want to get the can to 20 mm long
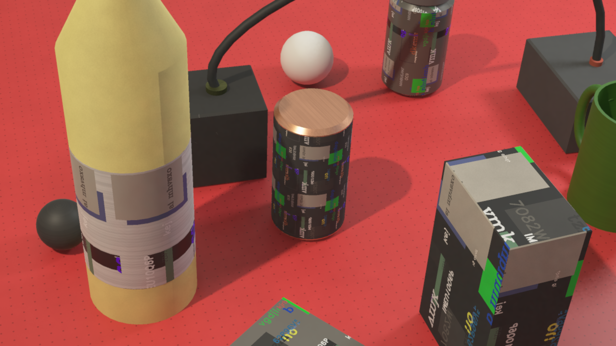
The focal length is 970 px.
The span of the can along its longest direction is 133 mm.
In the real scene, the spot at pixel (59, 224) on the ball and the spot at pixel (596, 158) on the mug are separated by 463 mm, point to point.
